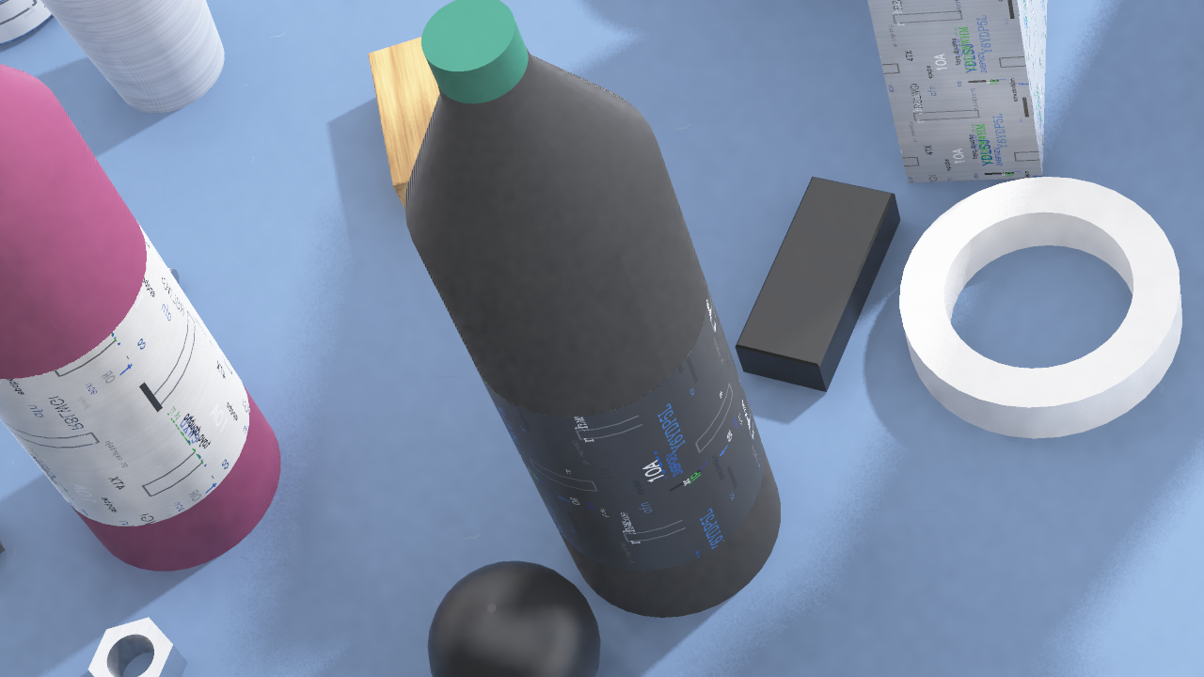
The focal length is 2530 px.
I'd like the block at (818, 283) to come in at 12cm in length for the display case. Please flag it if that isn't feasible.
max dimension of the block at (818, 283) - 9.2cm.
